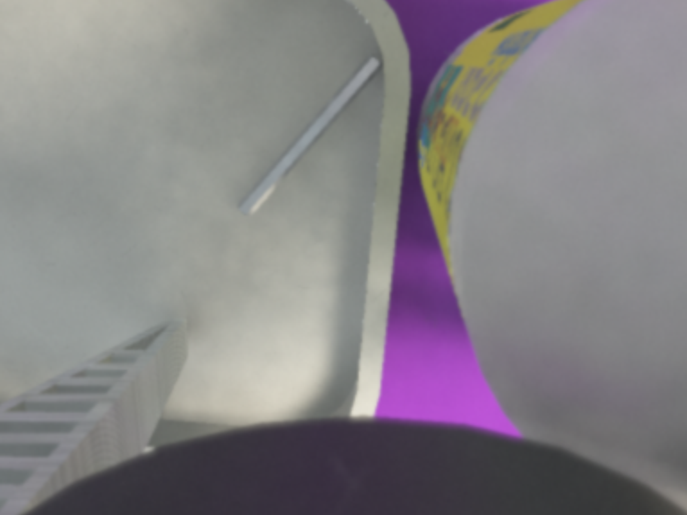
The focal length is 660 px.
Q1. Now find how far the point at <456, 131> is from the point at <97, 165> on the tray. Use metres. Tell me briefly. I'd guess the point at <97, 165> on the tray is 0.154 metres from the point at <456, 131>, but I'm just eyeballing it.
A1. roughly 0.1 metres

